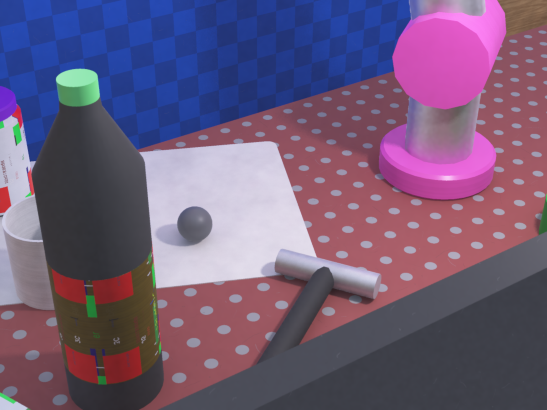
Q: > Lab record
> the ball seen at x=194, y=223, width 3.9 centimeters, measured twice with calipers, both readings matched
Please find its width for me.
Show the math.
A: Physical span ≈ 3.9 cm (given)
There's nothing to calculate: the width is 3.9 cm.
